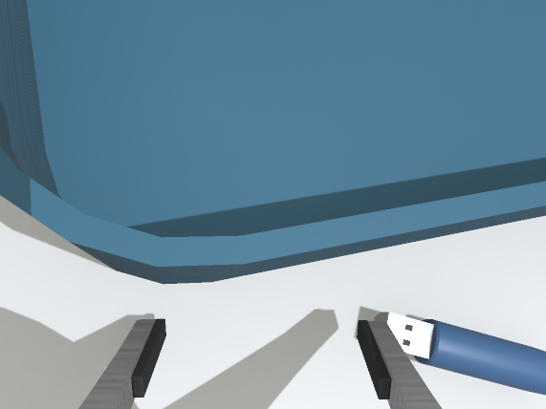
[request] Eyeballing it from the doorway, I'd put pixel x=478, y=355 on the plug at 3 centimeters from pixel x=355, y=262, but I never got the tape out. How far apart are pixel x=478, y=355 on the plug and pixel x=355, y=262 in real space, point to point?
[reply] Approximately 3.5 centimeters
